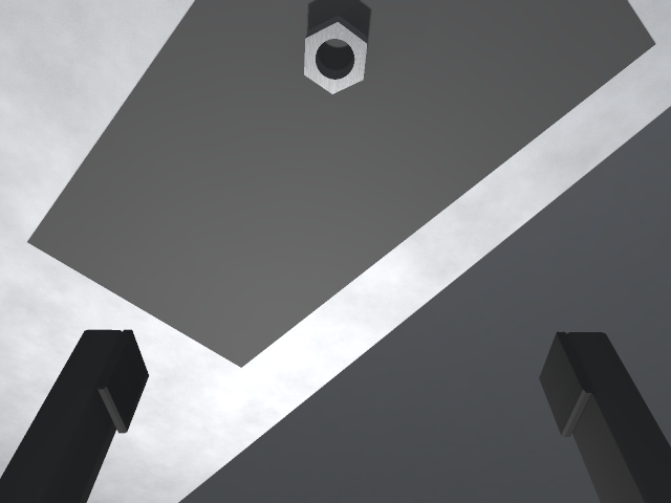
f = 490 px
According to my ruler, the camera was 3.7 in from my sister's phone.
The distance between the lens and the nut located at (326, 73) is 12.8 in.
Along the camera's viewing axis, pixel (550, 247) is 54.1 in out.
